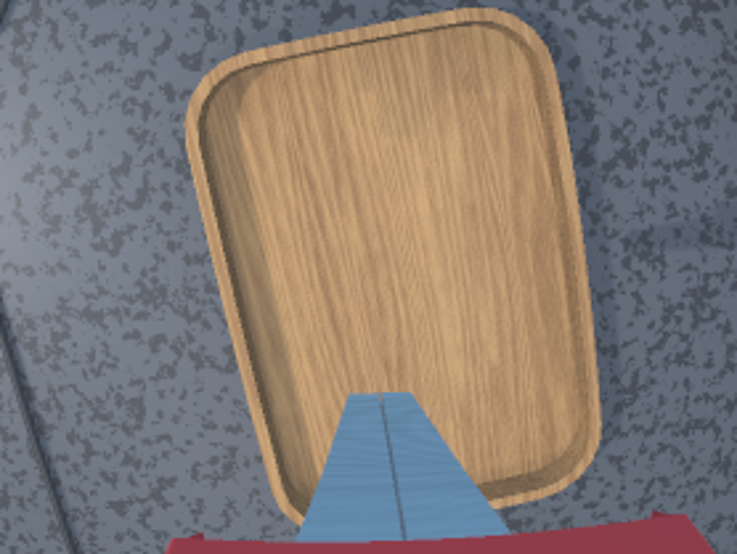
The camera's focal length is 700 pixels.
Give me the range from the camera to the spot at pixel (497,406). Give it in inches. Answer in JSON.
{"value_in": 11}
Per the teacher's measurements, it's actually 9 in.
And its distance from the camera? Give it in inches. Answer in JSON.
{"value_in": 9}
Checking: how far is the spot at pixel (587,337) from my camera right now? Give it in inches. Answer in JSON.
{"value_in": 8}
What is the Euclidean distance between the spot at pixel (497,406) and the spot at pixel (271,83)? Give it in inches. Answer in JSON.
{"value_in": 5}
